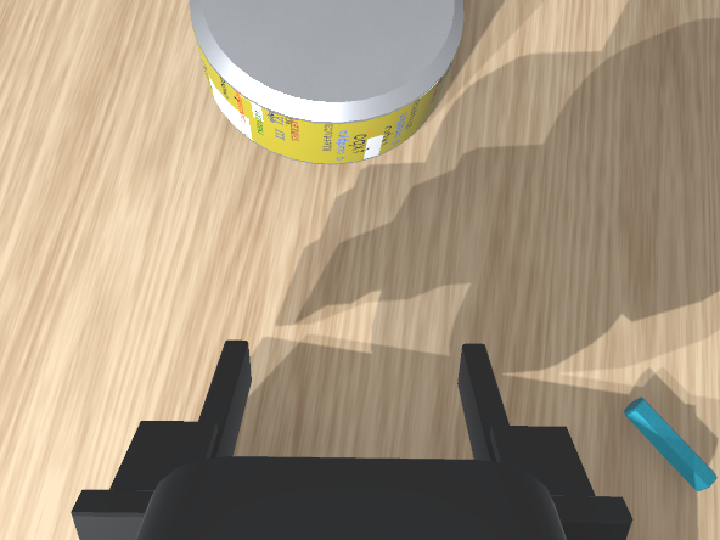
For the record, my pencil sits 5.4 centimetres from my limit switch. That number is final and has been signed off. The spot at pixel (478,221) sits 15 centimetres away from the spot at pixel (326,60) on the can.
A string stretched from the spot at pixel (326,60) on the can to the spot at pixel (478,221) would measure 15 centimetres.
